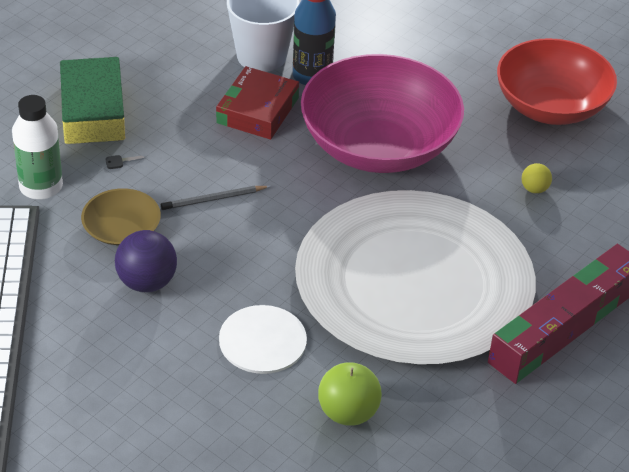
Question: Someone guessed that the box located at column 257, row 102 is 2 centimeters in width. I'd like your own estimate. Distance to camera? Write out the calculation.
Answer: Actual span: about 7.9 cm
Opposite edges: (226, 92), (288, 111)
Span in pixels = sqrt((288 - 226)^2 + (111 - 92)^2) = 65 px
Focal length: about 1580 px
Depth = focal length * actual span / span in pixels = 1580 * 7.9 / 65 = 192.0 cm
